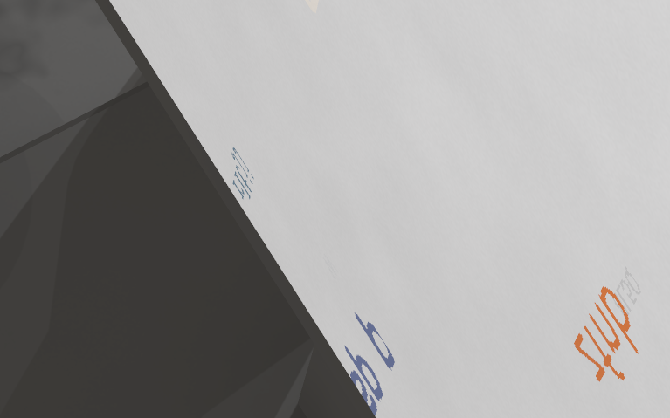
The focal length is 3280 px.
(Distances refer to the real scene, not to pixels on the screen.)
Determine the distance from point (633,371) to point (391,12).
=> 68 millimetres
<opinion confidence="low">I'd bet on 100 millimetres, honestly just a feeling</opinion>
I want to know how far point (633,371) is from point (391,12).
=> 68 millimetres
